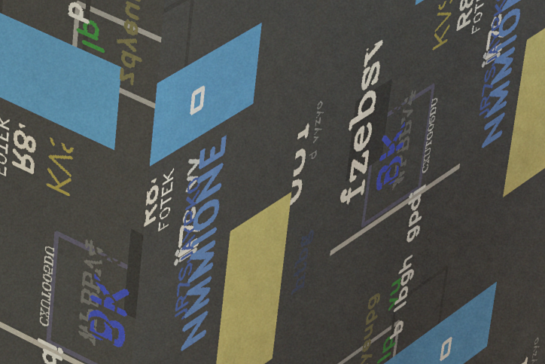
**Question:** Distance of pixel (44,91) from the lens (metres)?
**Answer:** 0.501 m

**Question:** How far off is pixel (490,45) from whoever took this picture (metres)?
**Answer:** 0.569 m

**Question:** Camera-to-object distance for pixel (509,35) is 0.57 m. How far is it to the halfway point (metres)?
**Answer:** 0.285 m

